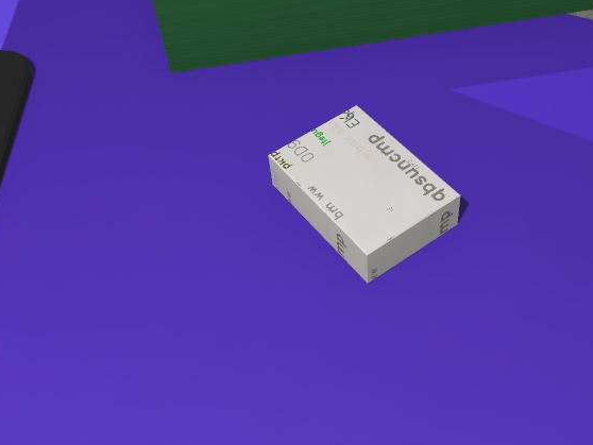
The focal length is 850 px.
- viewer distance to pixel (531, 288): 45.5 cm
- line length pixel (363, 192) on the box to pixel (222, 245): 8.8 cm
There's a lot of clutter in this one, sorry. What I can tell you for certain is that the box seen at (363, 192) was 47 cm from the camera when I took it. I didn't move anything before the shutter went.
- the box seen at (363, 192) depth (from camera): 47 cm
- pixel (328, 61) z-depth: 58.2 cm
